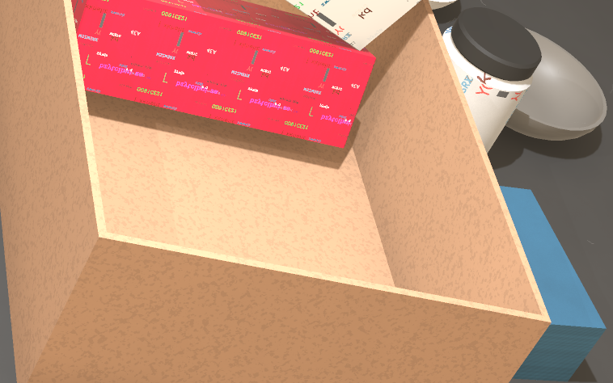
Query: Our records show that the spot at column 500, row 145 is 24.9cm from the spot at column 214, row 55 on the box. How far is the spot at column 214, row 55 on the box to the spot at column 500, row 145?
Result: 24.9cm
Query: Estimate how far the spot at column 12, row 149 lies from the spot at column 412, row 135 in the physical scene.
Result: 23.4cm
